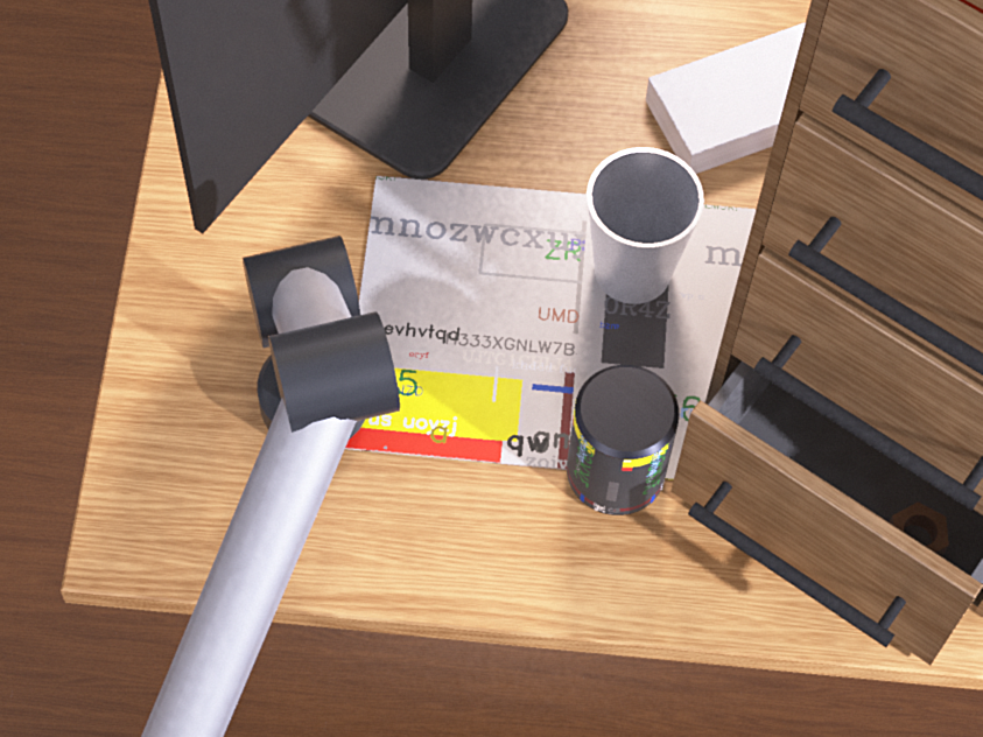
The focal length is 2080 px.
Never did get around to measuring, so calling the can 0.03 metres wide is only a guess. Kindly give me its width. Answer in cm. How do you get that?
Depth: about 146.5 cm
Endpoints: (571, 433), (672, 447)
Size in the image = sqrt((672 - 571)^2 + (447 - 433)^2) = 102 px
Real size = depth * size in the image / focal length = 146.5 * 102 / 2080 = 7.2 cm
